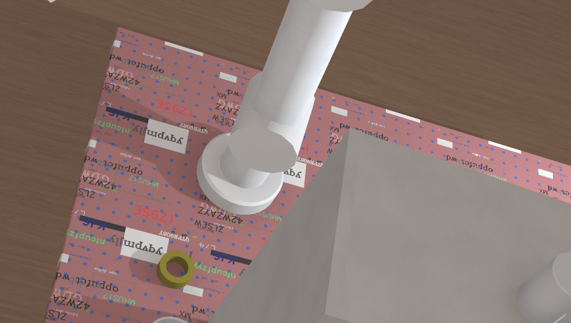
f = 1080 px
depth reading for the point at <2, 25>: 271 cm
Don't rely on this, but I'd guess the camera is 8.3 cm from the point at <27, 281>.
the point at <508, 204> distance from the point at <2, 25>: 188.4 cm
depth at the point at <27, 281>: 238.5 cm
